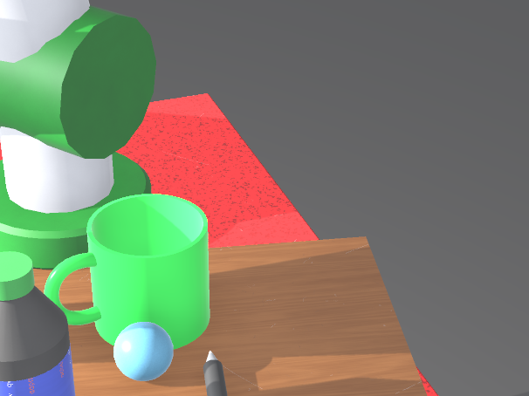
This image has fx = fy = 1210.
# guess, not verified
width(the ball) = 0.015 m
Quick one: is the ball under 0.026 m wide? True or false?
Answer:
False
